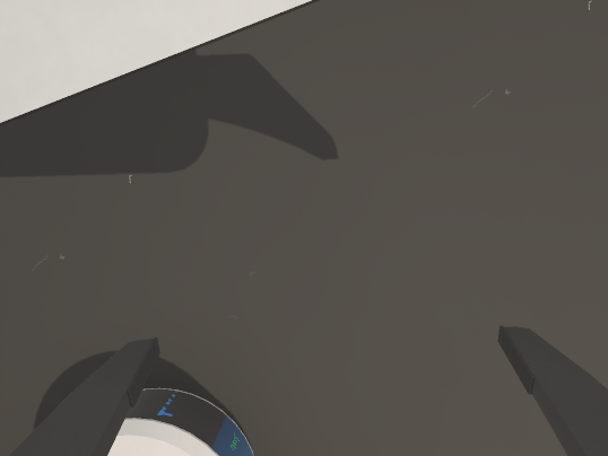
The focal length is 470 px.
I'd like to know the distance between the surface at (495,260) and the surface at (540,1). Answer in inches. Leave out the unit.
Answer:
4.2
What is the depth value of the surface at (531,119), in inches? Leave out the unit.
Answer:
7.5
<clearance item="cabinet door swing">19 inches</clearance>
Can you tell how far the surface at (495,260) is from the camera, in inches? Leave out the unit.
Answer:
7.7
